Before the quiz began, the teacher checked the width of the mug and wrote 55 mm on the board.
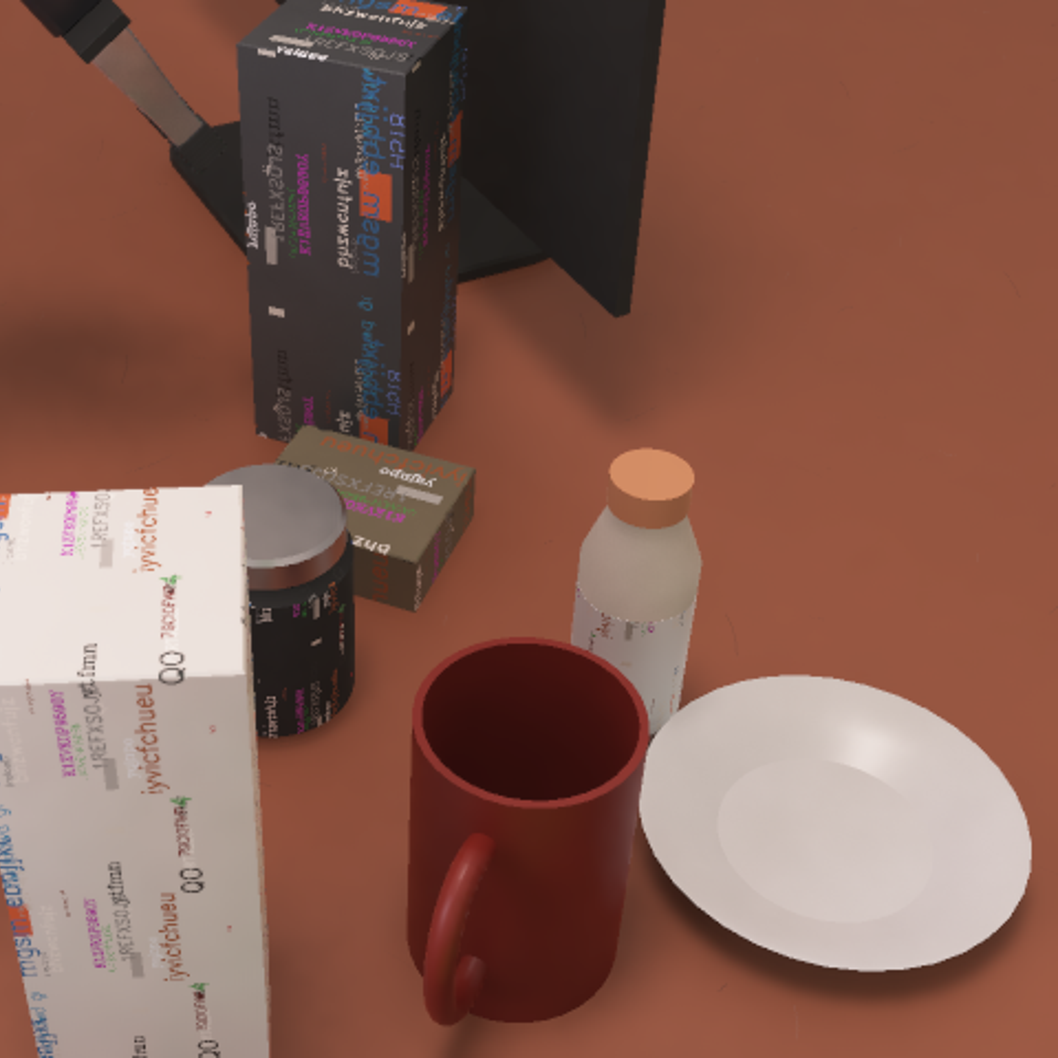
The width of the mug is 55 mm.
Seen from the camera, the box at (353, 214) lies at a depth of 577 mm.
